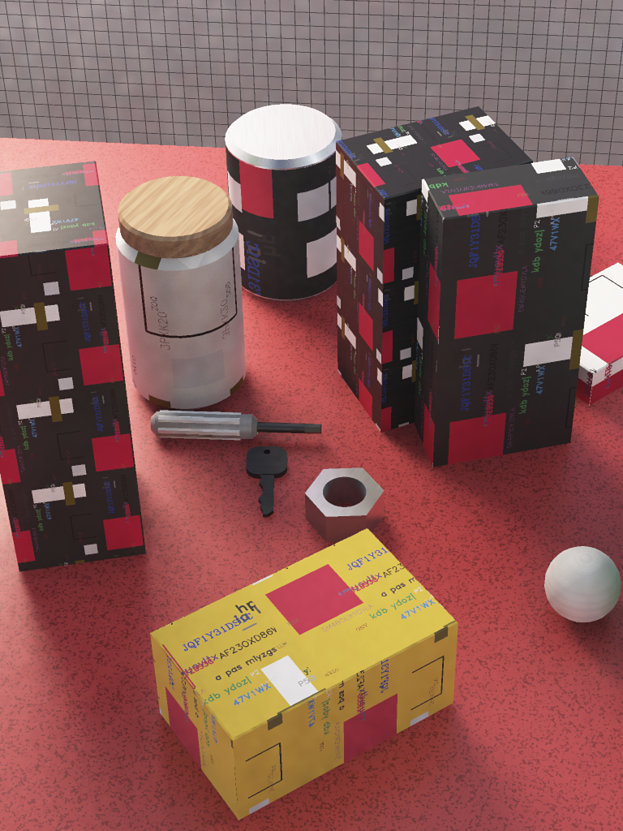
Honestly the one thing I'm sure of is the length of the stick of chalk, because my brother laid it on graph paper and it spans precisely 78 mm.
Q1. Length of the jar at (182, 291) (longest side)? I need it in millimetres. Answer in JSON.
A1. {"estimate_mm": 140}

